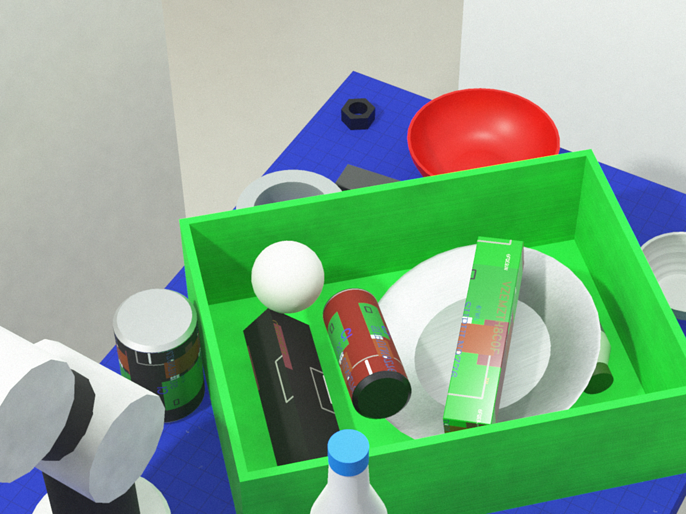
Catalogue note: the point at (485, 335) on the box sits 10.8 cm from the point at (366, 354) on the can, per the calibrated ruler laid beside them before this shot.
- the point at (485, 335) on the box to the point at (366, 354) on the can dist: 10.8 cm
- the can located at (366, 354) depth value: 138.8 cm
